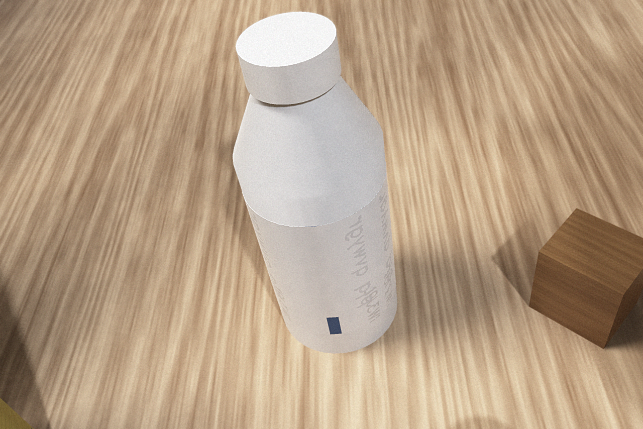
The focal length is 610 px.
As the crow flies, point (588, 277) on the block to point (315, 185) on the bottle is 4.3 in.
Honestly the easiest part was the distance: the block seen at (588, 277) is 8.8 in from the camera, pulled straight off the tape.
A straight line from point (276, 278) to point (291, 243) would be 1.2 in long.
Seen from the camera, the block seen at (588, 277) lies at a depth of 8.8 in.
